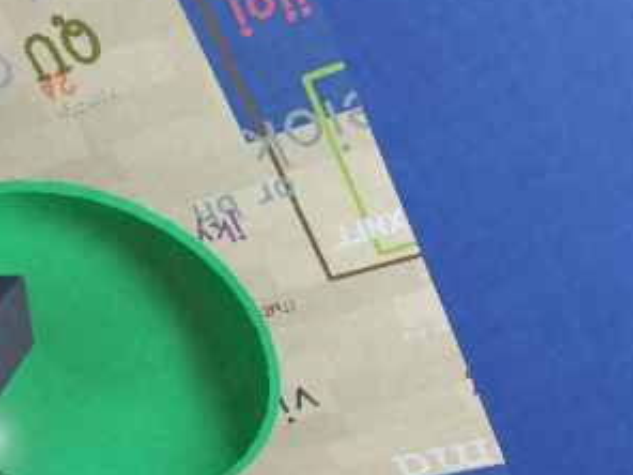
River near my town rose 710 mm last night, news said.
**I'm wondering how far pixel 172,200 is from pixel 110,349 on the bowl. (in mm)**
55

